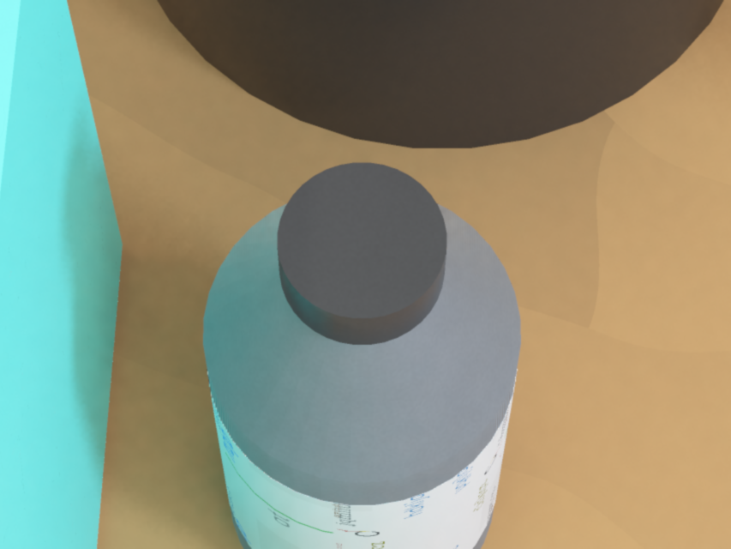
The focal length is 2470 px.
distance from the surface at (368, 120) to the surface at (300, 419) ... 15 cm
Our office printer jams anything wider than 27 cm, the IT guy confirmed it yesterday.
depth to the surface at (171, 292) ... 59 cm
